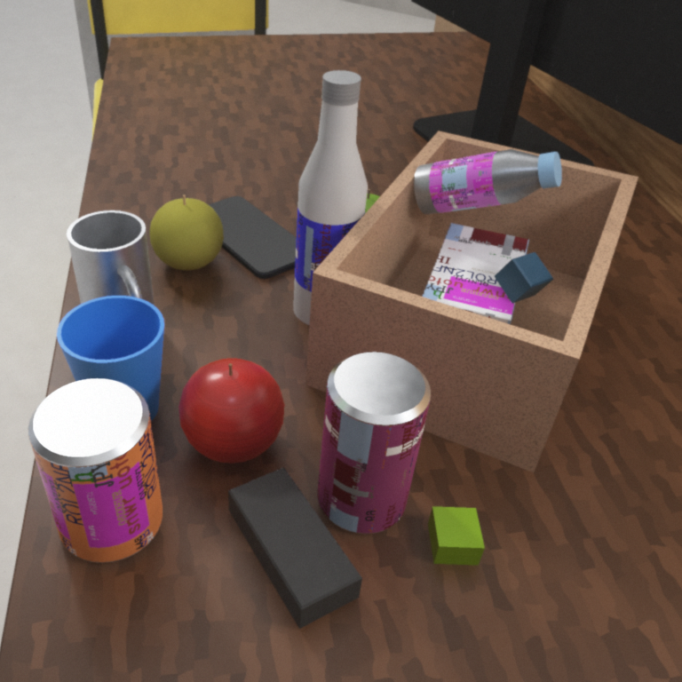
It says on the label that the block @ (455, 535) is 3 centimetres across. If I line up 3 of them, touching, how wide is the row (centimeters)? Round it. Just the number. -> 9
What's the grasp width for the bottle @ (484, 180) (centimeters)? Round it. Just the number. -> 4
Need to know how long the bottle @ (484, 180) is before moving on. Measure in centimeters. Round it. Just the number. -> 11
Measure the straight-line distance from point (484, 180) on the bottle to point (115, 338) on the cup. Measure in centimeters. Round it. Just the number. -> 30
